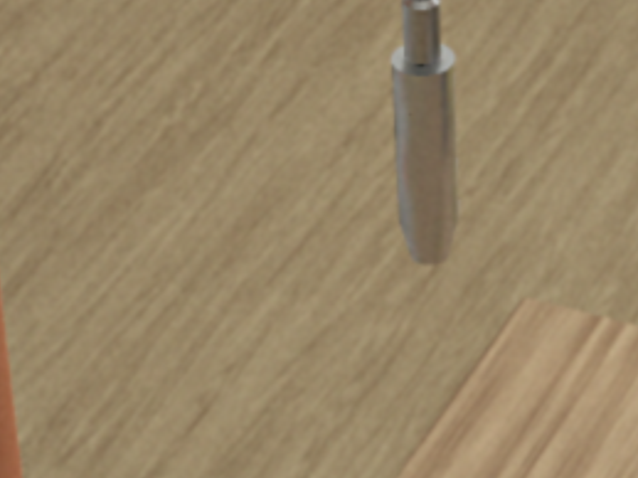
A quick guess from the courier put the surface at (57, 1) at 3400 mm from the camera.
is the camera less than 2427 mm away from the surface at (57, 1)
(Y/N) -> N
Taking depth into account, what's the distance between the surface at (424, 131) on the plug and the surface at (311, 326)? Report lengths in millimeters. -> 2005 mm
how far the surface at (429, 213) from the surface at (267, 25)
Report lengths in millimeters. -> 2312 mm
